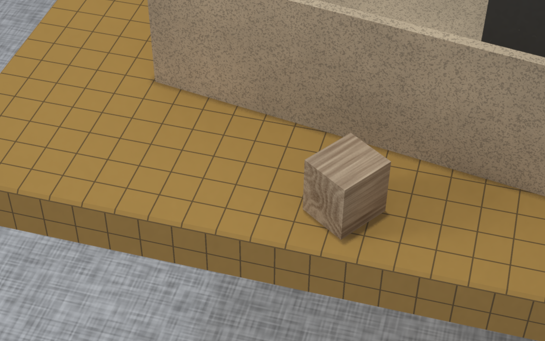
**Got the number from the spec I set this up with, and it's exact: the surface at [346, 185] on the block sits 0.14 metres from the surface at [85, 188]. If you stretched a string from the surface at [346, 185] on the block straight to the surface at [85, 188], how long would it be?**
I get 0.14 metres.

